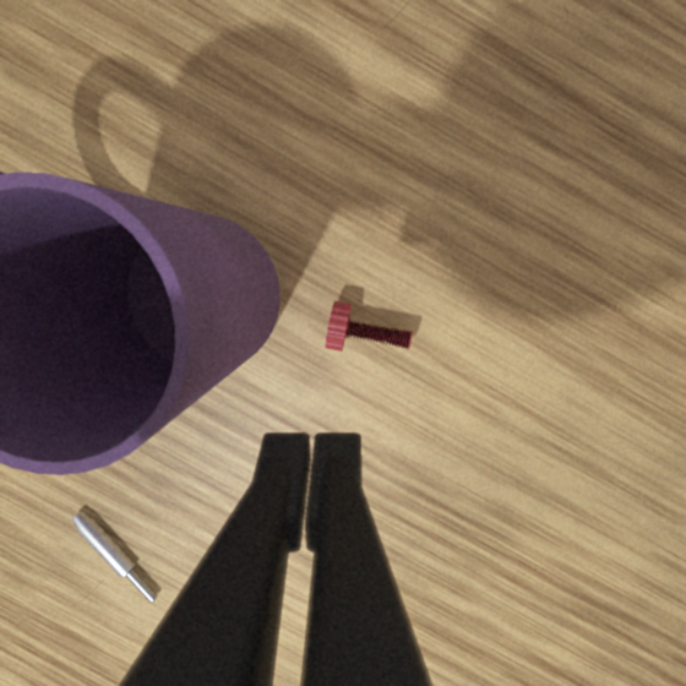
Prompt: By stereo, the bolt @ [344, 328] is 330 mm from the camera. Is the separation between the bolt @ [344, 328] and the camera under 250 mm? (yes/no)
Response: No

